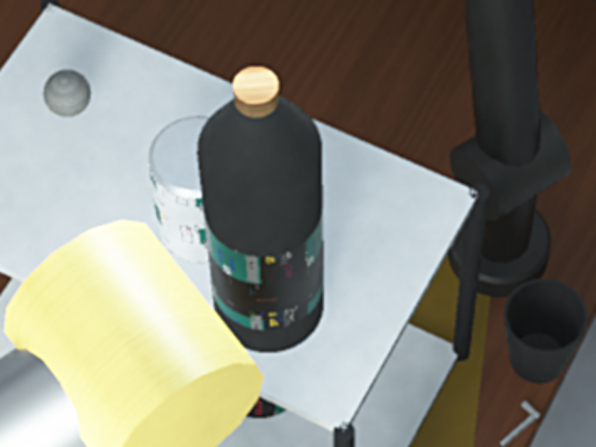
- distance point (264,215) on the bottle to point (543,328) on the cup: 23 inches
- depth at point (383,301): 64 inches
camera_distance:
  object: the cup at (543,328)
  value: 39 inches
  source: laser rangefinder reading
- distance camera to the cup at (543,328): 39 inches
